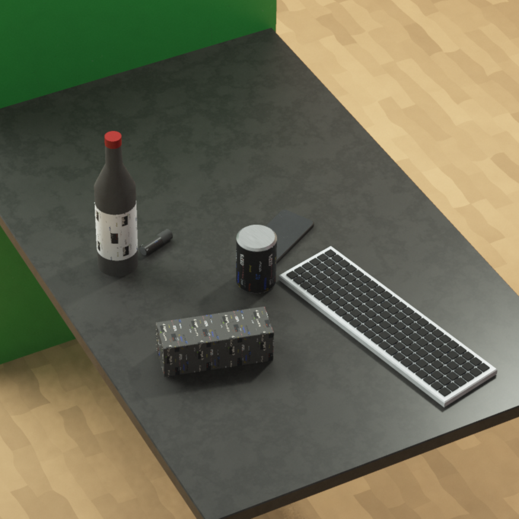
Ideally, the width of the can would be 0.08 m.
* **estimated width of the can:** 0.07 m
